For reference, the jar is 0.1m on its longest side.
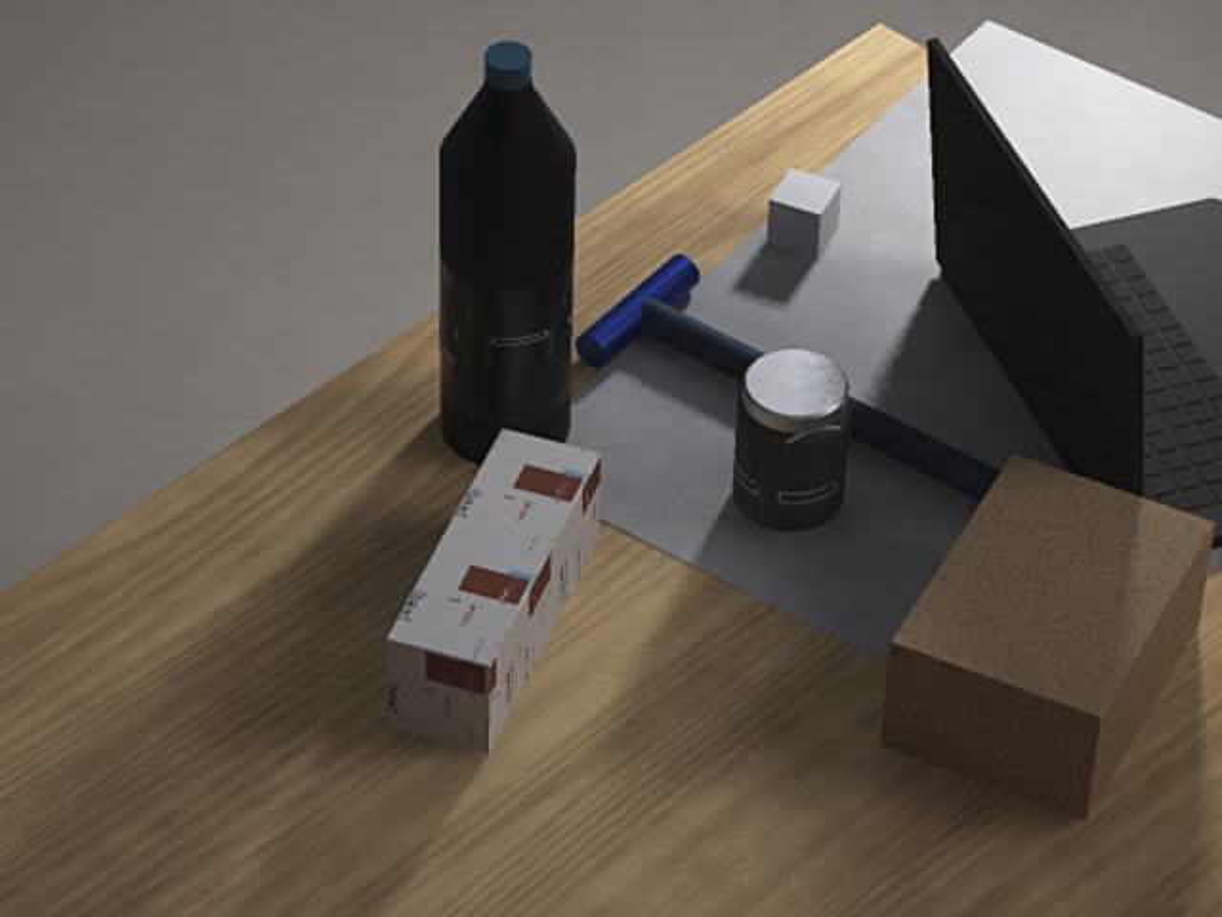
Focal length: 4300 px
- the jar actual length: 0.1m
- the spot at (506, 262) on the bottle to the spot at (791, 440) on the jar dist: 0.18m
